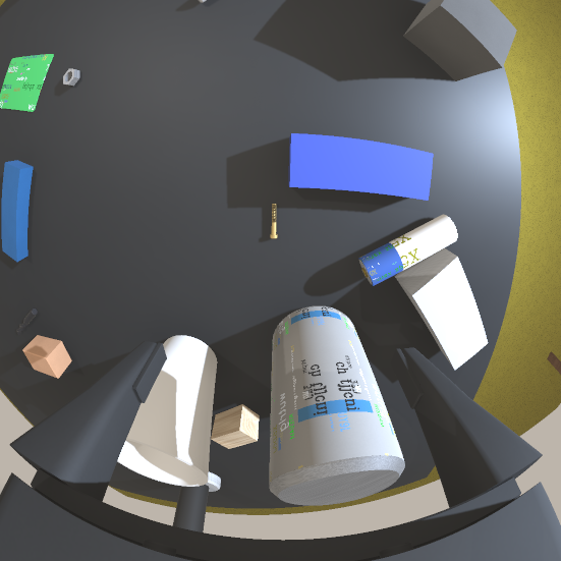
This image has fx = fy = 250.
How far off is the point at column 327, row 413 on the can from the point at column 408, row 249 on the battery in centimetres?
10.8 cm
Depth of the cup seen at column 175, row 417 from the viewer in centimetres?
12.1 cm, roughly.
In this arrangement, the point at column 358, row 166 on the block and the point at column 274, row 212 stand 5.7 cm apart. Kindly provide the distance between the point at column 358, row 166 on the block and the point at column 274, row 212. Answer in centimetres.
Straight line: 5.7 cm.
